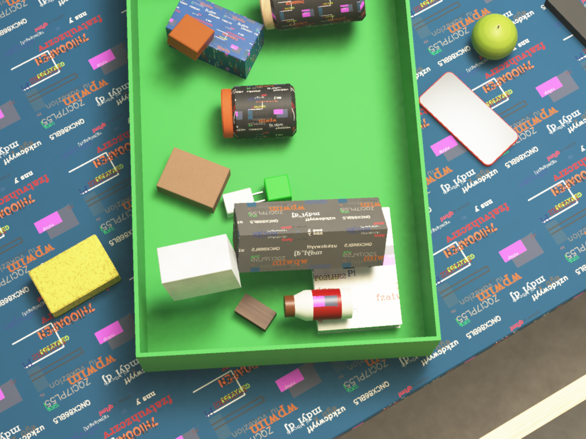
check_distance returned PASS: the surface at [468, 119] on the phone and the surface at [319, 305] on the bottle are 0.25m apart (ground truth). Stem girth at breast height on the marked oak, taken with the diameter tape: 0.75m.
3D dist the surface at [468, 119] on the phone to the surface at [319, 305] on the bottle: 0.25m
